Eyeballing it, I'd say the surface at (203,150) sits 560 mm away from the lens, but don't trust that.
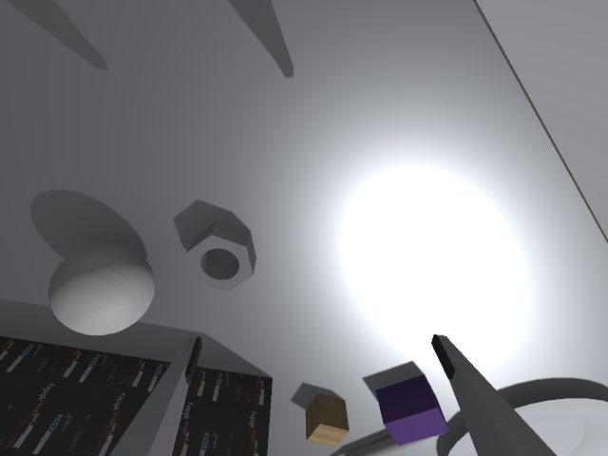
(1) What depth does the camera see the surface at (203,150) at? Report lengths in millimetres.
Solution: about 195 mm
